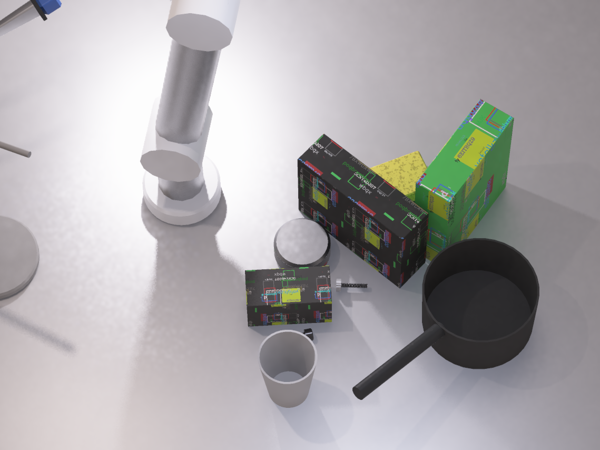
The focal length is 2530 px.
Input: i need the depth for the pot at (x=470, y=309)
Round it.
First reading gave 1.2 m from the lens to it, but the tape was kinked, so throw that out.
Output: roughly 3.7 m
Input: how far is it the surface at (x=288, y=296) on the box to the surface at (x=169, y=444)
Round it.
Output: roughly 0.3 m
